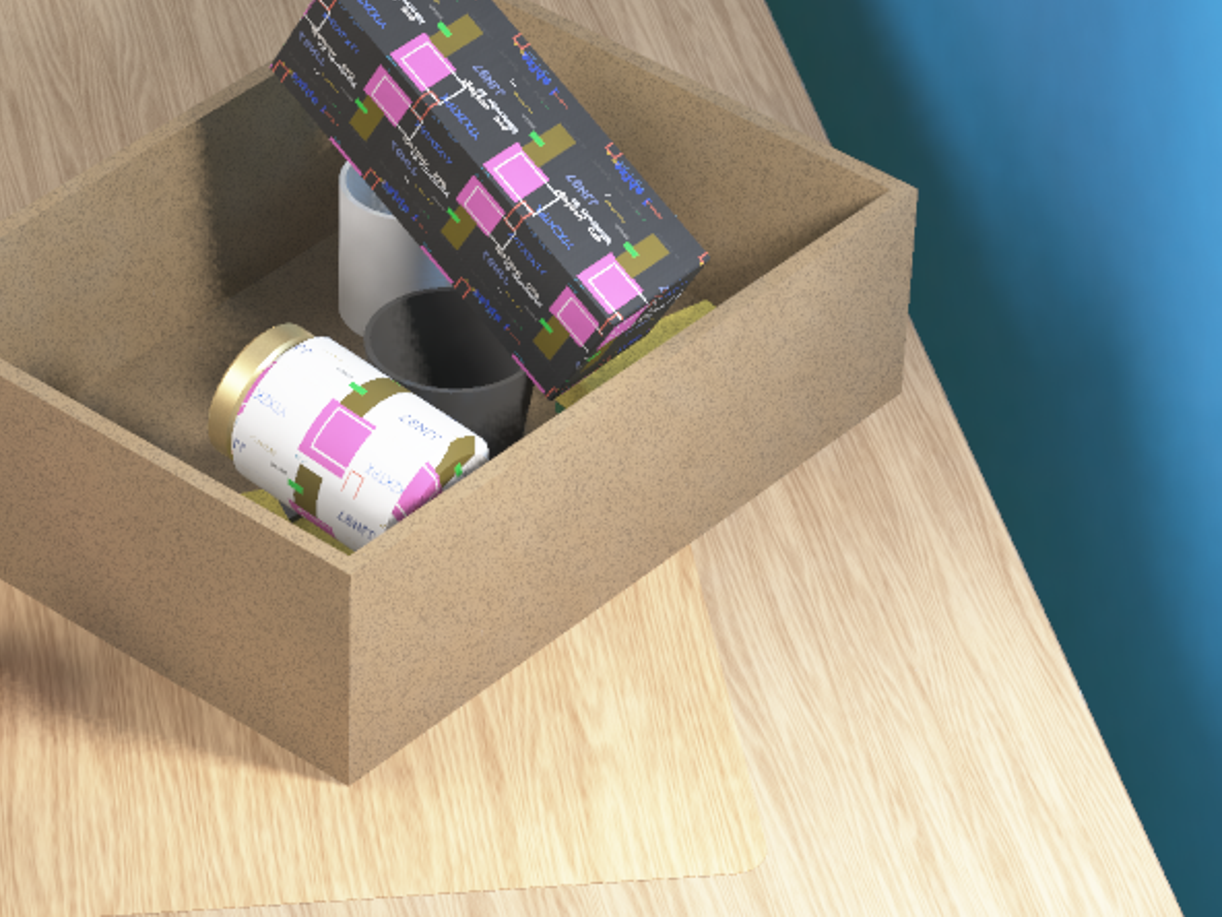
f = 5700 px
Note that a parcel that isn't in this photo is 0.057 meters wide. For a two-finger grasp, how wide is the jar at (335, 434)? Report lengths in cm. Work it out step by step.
Depth ~ 257.3 cm
Endpoints: (295, 509), (384, 375)
Size in the image = sqrt((384 - 295)**2 + (509 - 375)**2) = 161 px
True size = depth * size in the image / focal length = 257.3 * 161 / 5700 = 7.3 cm
